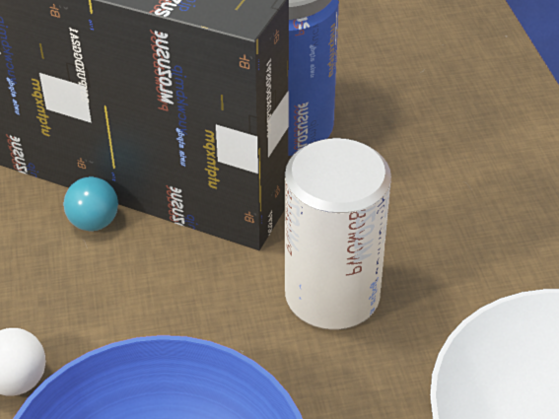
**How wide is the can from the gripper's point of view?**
2.5in

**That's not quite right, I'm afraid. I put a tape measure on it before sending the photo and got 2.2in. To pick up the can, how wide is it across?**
2.2in

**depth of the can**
23.3in

